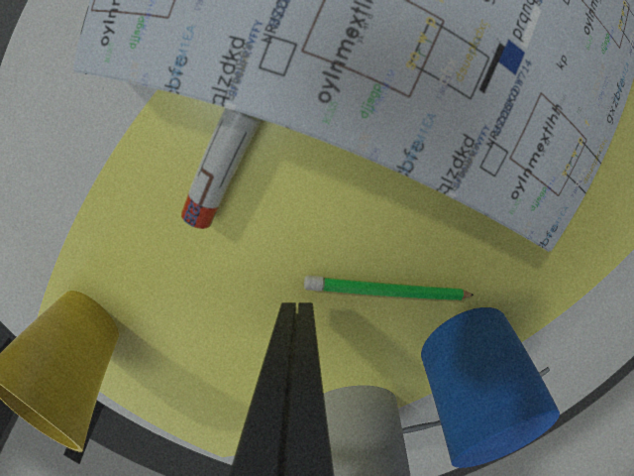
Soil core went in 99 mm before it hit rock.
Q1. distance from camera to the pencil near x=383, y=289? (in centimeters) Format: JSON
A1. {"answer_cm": 14}

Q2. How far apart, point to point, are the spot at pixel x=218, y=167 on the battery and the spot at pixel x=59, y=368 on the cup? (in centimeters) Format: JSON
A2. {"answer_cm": 14}

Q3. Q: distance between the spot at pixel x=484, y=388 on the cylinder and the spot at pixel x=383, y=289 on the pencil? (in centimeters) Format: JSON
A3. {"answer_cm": 7.3}

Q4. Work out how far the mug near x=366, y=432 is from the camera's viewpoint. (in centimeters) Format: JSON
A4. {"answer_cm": 15.9}

